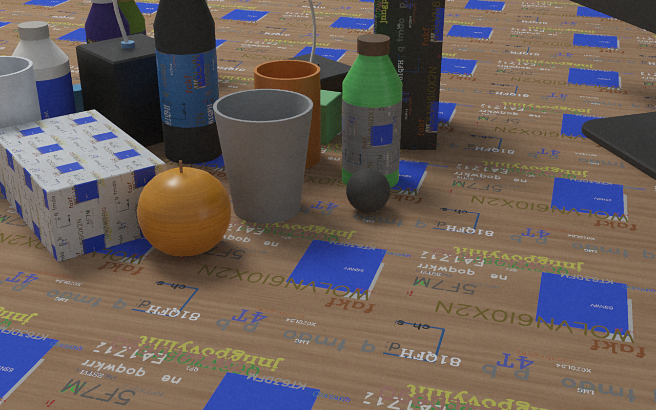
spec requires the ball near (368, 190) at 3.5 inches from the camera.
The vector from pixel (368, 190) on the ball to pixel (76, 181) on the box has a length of 9.7 inches.
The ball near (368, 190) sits 29.3 inches from the camera.
